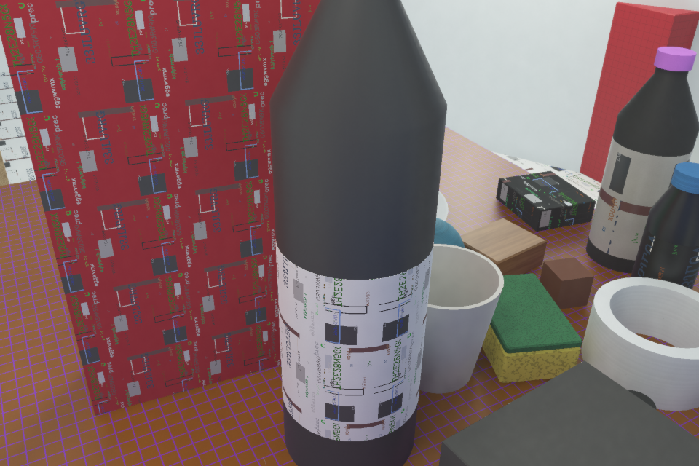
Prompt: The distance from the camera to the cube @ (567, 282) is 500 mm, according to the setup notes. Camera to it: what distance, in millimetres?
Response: 500 mm.

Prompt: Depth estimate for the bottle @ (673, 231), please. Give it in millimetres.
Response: Roughly 458 mm.

